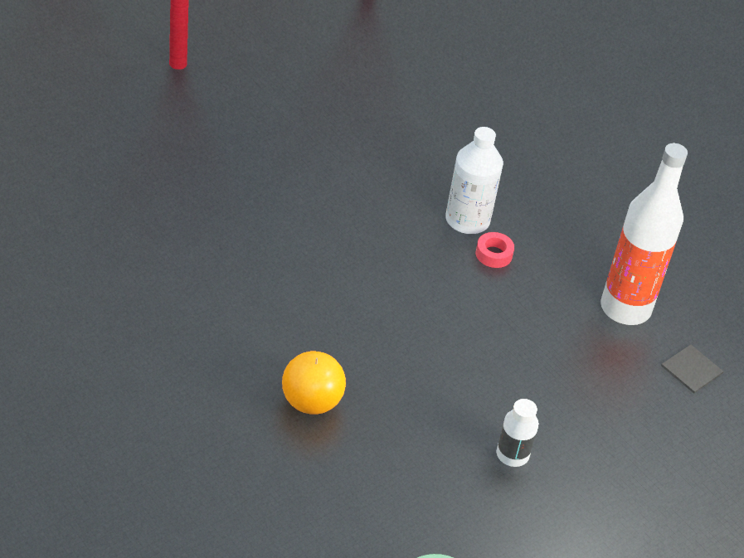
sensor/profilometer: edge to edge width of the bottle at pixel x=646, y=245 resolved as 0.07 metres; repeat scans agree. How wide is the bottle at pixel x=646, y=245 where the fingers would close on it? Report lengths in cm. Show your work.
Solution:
Actual size = 7.0 cm (as stated)
There's nothing to calculate: the width is 7.0 cm.
